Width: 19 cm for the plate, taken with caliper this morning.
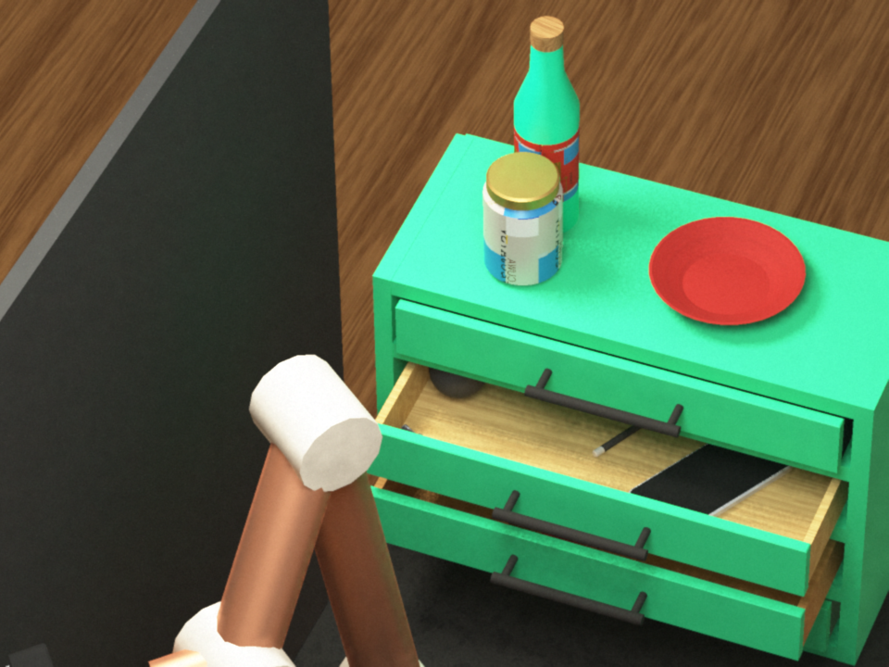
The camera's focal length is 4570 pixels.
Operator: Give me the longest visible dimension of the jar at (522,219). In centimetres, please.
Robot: Approx. 16 cm
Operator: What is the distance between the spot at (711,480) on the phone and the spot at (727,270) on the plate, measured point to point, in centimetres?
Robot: Approx. 26 cm
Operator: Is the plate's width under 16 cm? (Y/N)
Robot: N
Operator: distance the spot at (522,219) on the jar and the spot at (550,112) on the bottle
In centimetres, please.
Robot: Approx. 13 cm
